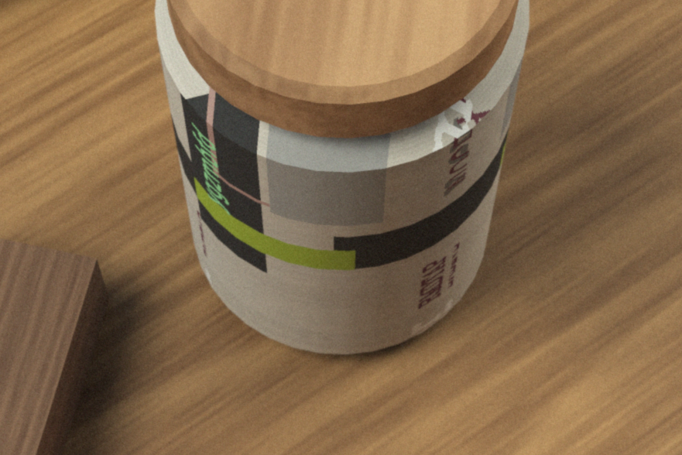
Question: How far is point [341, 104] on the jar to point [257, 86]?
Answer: 0.013 m

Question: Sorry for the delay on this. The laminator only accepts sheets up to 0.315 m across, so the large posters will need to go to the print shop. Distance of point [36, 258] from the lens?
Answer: 0.343 m

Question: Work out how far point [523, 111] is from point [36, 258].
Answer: 0.115 m

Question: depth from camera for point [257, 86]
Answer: 0.261 m

